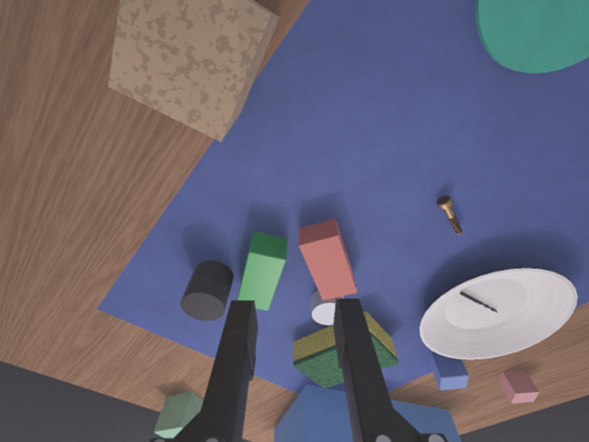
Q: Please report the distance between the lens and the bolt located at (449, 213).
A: 23.3 centimetres.
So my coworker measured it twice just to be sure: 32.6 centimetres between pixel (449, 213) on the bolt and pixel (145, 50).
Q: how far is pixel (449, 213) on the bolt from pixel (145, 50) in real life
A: 32.6 centimetres.
